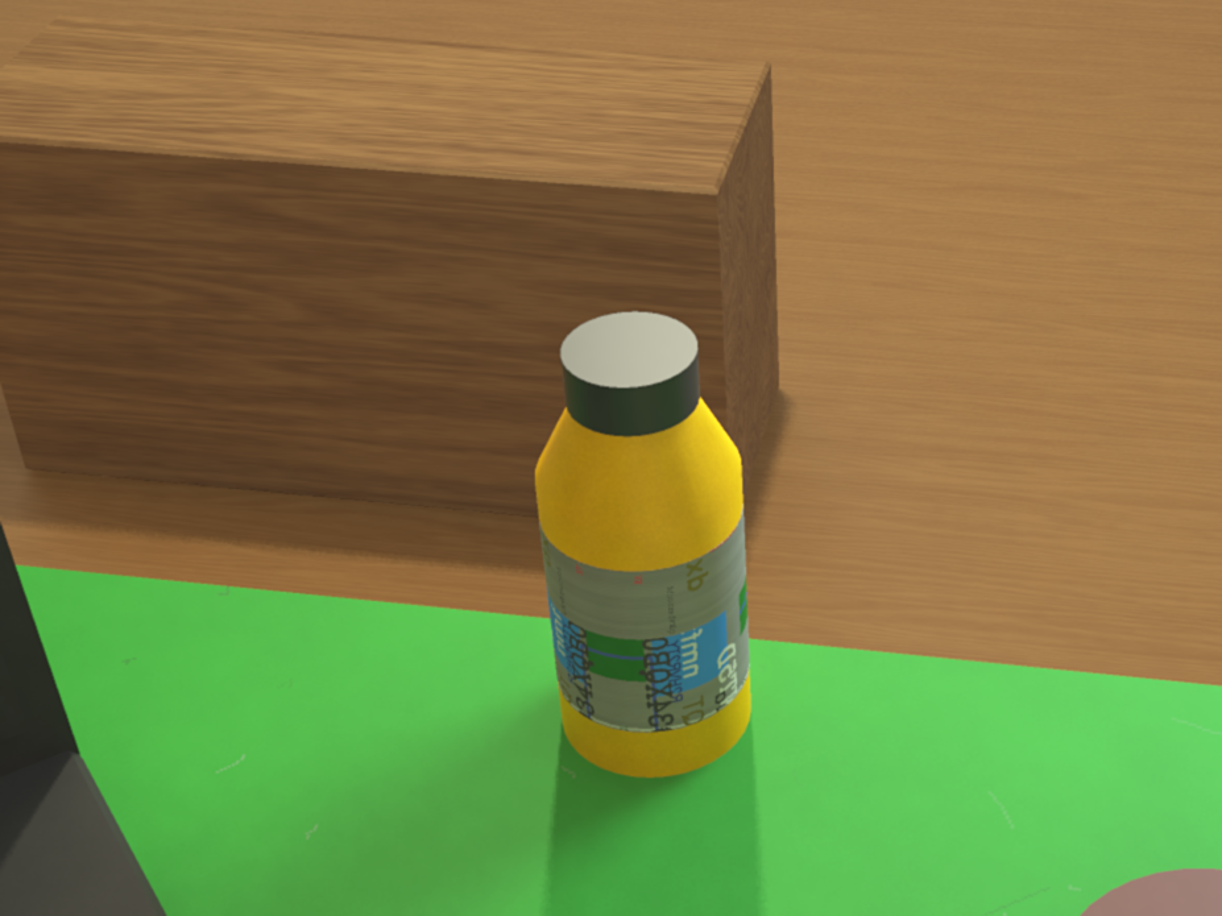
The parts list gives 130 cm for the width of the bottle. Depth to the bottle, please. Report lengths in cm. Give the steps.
130 cm can't be right, so I'll go by the picture.
True size ≈ 4.6 cm
Edges: (542, 549), (744, 539)
Size in pixels = √((744 - 542)² + (549 - 539)²) = 202 px
Focal length ≈ 2070 px
Distance = focal length · true size / size in pixels = 2070 · 4.6 / 202 = 47.1 cm
